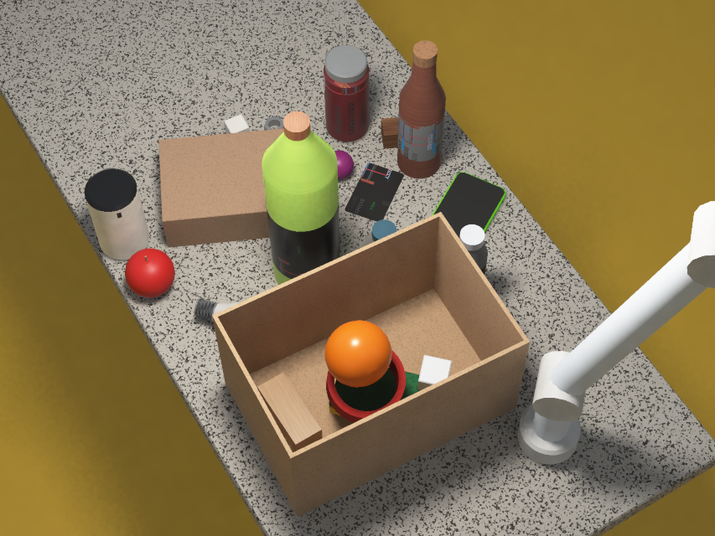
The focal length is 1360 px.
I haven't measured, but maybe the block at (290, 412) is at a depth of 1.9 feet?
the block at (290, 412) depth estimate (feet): 5.4
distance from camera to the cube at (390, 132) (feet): 6.1
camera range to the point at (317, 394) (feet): 5.5
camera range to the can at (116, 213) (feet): 5.5
